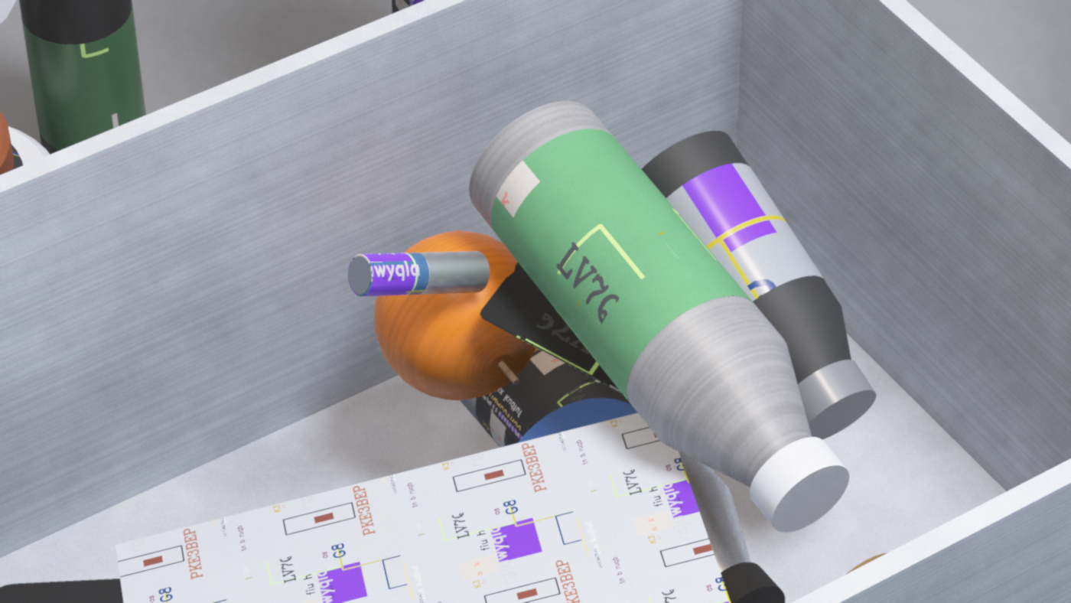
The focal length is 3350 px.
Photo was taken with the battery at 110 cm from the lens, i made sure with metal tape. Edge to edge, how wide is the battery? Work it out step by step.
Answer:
Distance = 110.0 cm (given)
Edges: (418, 252), (419, 294)
Apparent size = sqrt((419 - 418)**2 + (294 - 252)**2) = 42 px
True size = distance * apparent size / focal length = 110.0 * 42 / 3350 = 1.4 cm
